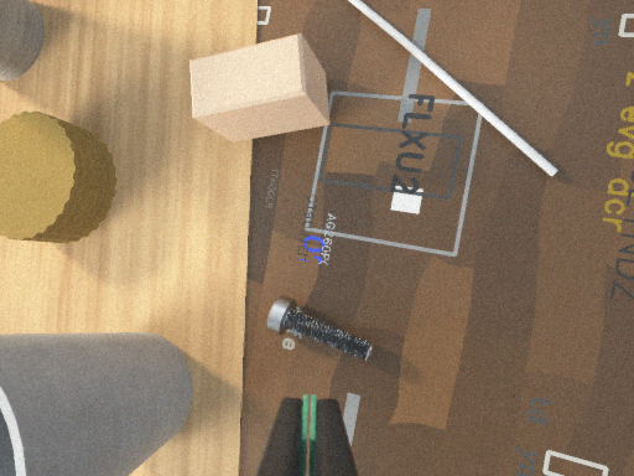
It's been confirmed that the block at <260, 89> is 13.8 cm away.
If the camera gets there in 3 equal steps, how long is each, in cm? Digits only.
4.6
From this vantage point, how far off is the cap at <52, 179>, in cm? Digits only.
17
